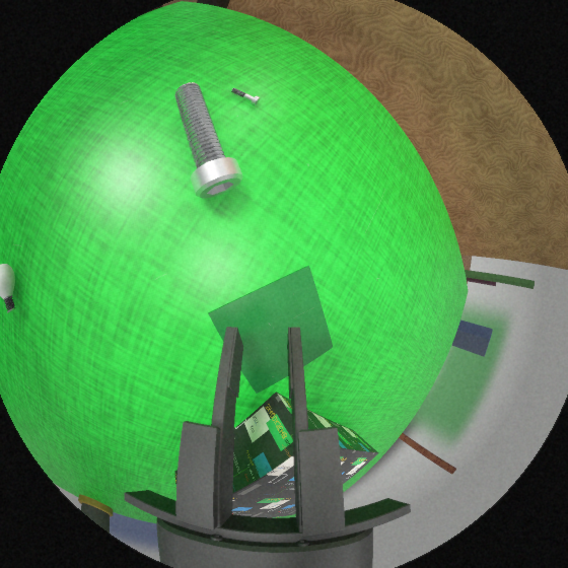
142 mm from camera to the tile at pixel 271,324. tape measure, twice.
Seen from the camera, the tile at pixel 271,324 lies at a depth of 142 mm.
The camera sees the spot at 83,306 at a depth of 81 mm.
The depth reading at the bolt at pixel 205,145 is 84 mm.
